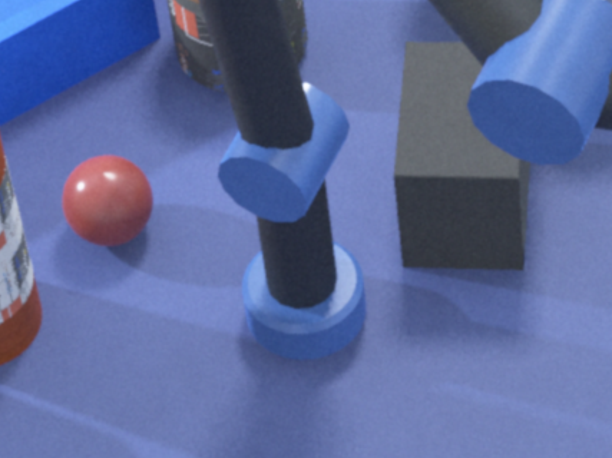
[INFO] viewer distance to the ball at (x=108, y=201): 2.06 meters
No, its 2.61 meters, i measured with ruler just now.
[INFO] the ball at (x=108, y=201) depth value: 2.61 meters
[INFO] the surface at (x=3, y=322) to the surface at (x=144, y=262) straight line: 0.14 meters
